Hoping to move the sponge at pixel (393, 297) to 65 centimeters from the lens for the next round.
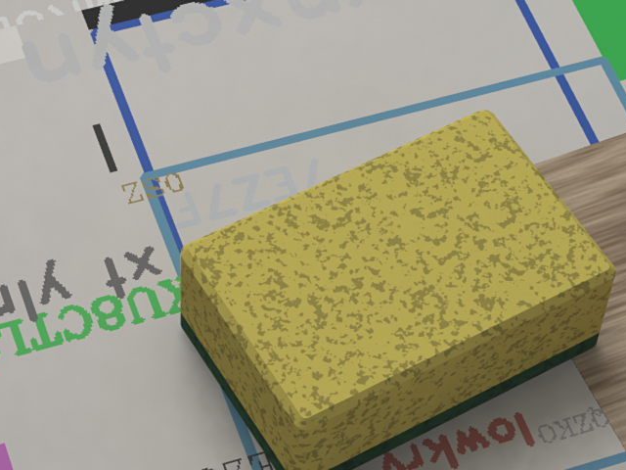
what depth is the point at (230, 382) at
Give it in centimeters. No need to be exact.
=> About 62 centimeters.
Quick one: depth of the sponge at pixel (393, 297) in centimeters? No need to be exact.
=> 61 centimeters, roughly.
